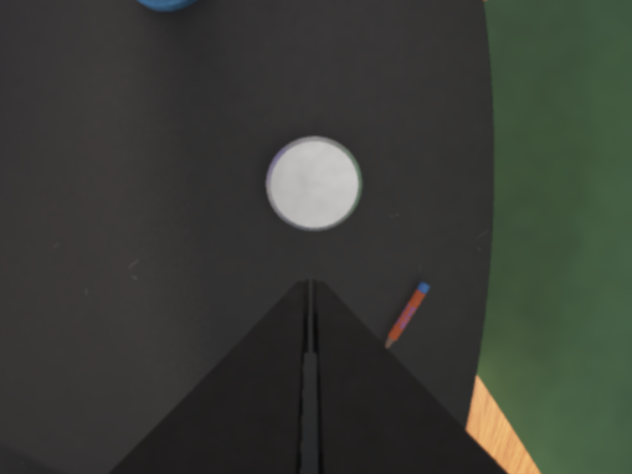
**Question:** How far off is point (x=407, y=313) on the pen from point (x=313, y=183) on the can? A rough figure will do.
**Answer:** 18 centimetres

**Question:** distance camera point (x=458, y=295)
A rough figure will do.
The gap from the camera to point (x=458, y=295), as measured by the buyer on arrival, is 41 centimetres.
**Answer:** 41 centimetres

